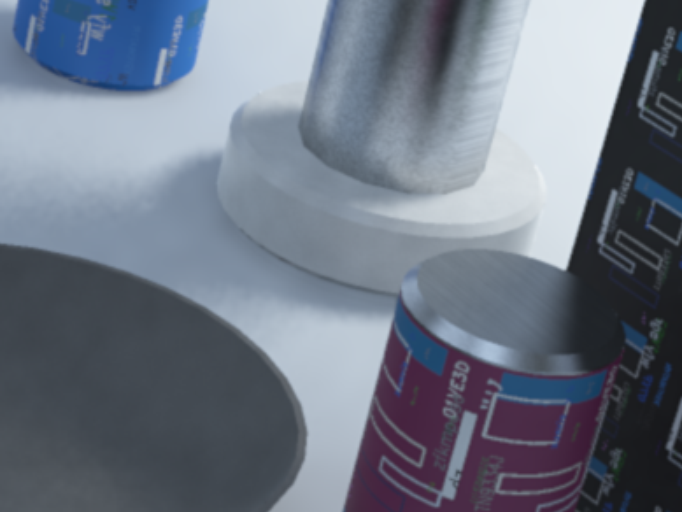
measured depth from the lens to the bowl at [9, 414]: 932 millimeters
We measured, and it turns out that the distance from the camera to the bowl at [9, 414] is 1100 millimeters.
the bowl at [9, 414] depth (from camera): 1100 millimeters
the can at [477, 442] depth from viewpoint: 990 millimeters
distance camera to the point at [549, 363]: 978 millimeters
